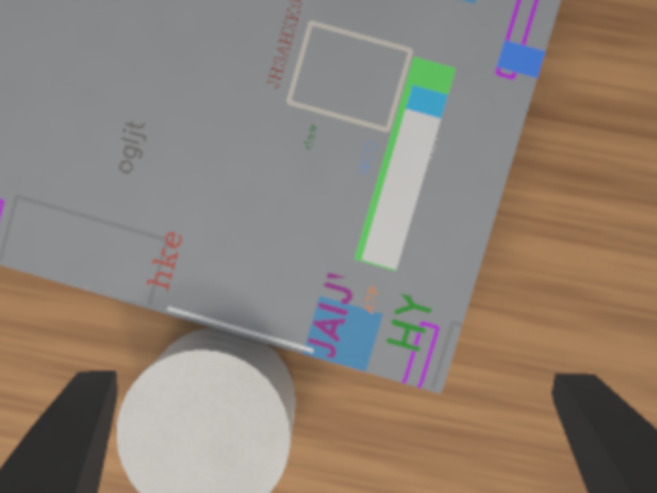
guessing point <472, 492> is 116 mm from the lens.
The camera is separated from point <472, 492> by 206 mm.
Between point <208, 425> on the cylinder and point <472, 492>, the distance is 67 mm.
